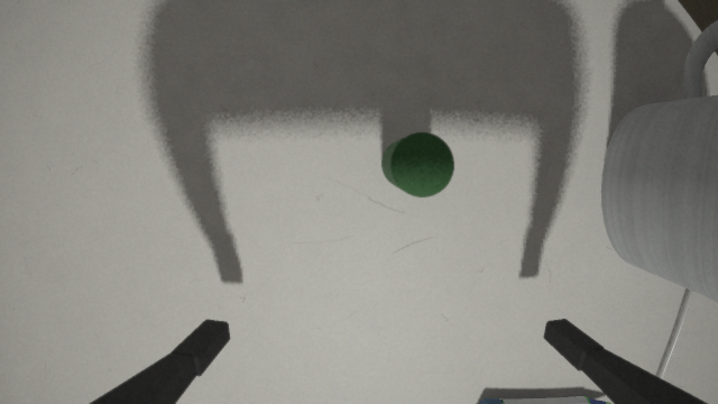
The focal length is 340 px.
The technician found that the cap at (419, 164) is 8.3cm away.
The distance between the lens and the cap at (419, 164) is 8.3cm.
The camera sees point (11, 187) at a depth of 10.8cm.
